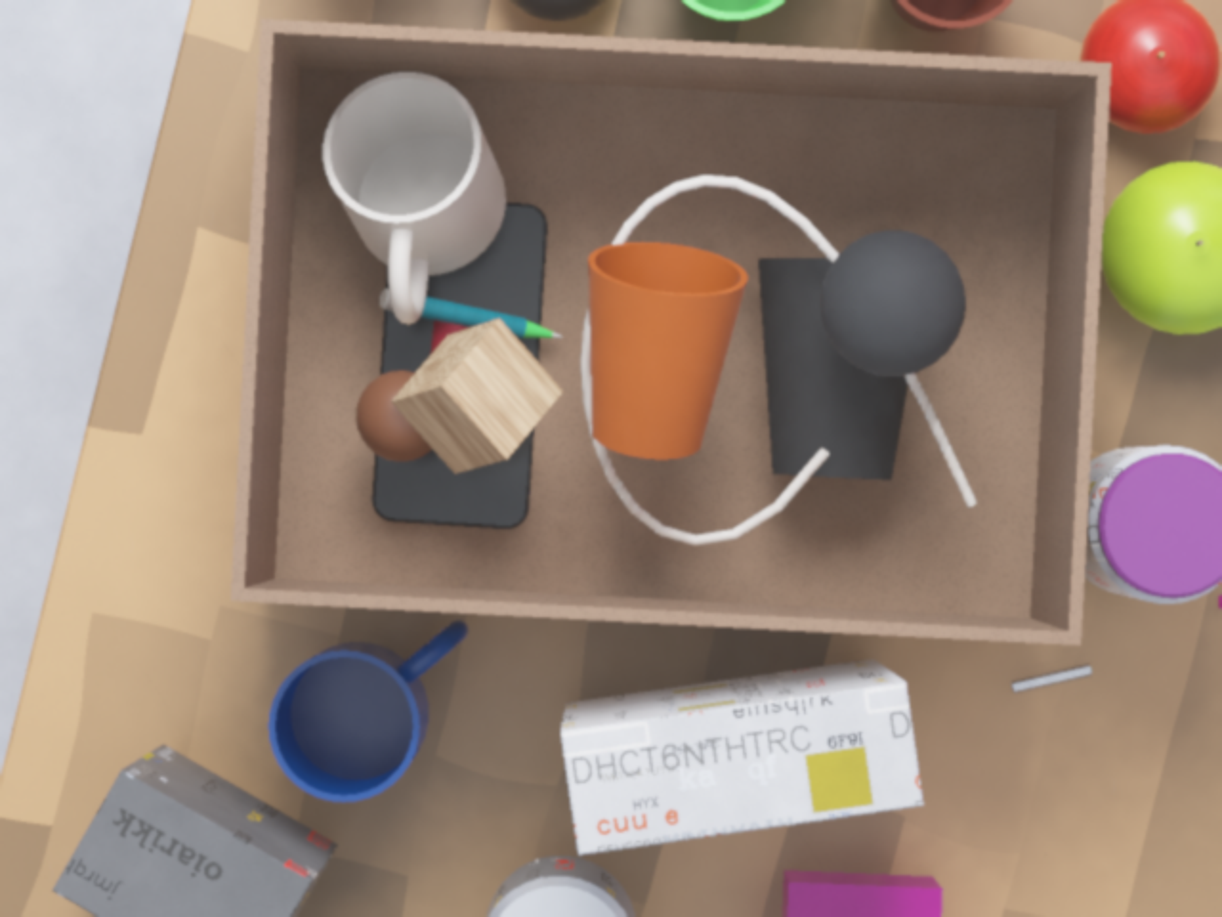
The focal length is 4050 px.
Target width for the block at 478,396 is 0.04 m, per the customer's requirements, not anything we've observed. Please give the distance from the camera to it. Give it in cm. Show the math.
Real span ≈ 6.3 cm
Edge pixels: (428, 441), (528, 351)
Span in the image = √((528 - 428)² + (441 - 351)²) = 135 px
Distance from the camera = focal length × real span / span in the image = 4050 × 6.3 / 135 = 189.0 cm
